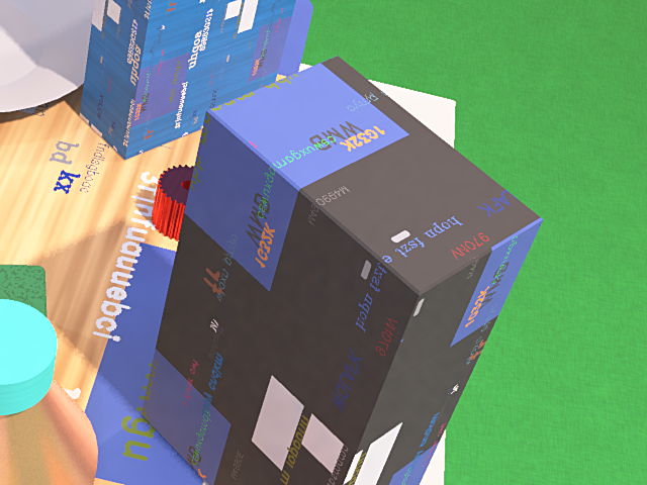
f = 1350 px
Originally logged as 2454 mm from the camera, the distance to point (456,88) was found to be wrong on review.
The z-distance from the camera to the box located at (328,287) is 434 mm.
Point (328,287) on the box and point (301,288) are 13 mm apart.
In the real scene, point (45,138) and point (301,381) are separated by 255 mm, point to point.
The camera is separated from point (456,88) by 1848 mm.
